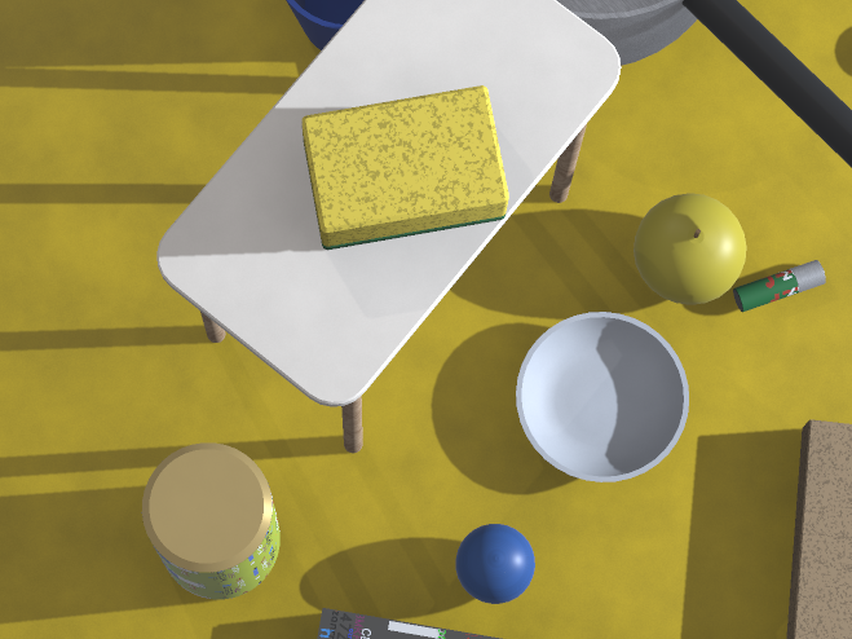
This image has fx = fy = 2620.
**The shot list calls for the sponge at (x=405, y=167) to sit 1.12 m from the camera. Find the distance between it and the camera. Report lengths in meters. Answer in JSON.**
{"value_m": 1.24}

